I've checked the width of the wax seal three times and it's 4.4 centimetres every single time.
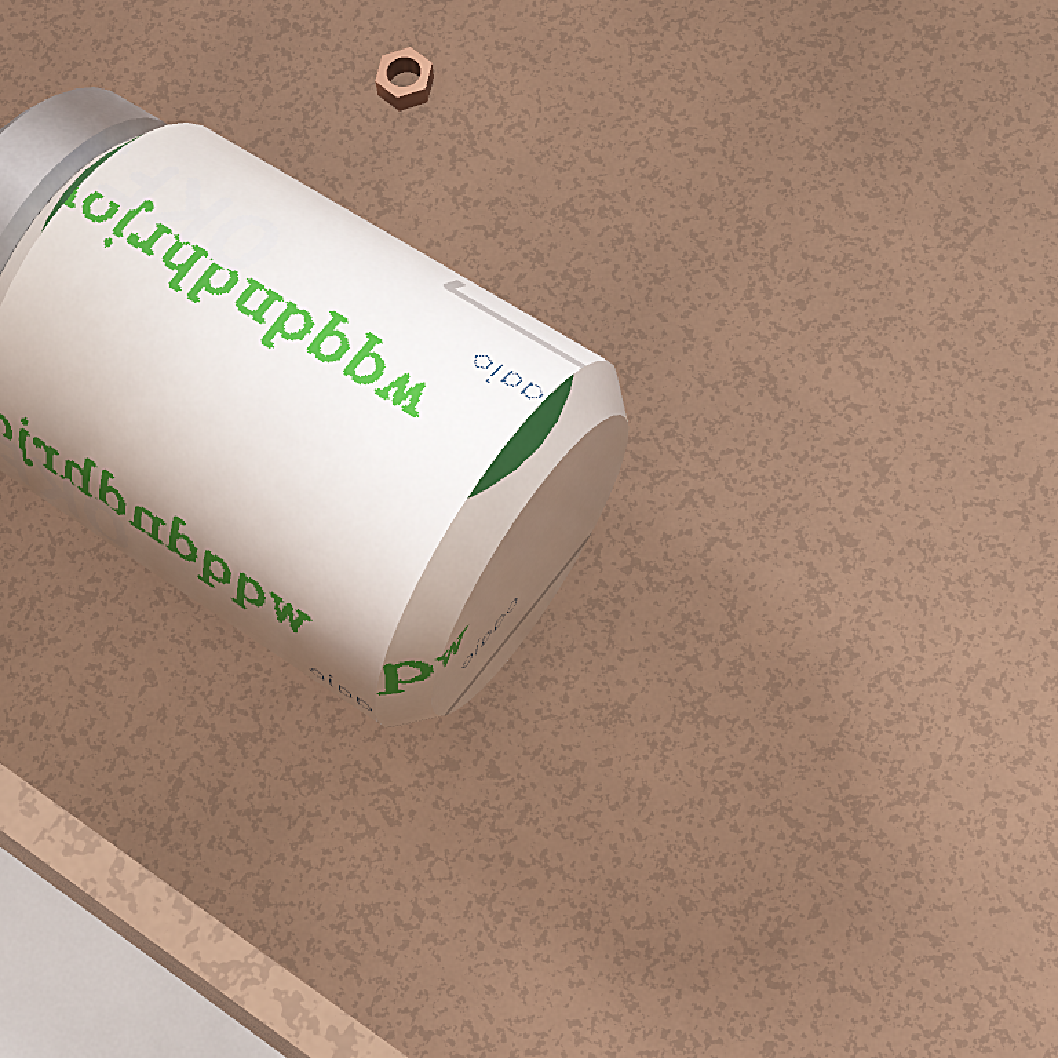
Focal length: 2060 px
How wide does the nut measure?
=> 1.1 centimetres
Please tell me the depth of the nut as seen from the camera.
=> 38.6 centimetres
